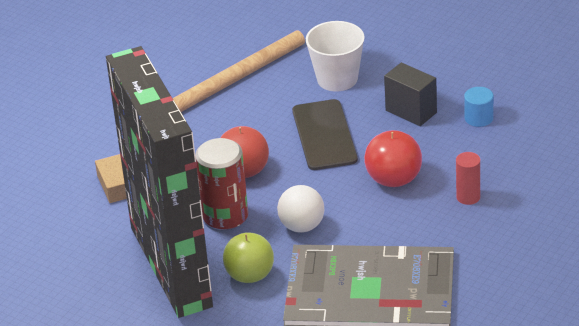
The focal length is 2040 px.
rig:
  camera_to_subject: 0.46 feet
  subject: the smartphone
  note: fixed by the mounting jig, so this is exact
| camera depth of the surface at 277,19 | 11 feet |
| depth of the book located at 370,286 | 9 feet |
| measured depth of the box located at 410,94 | 10 feet |
